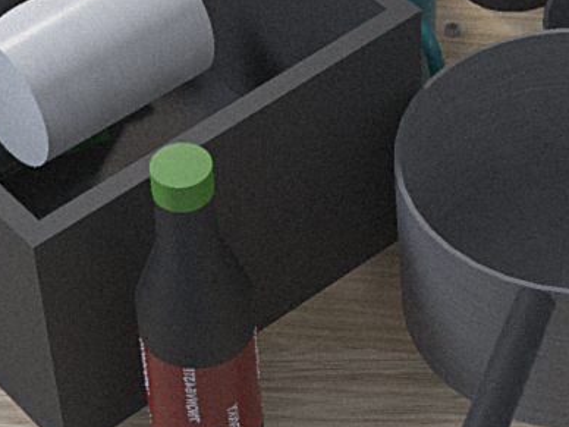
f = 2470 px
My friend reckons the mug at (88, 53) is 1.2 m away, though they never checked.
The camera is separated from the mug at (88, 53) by 1.3 m.
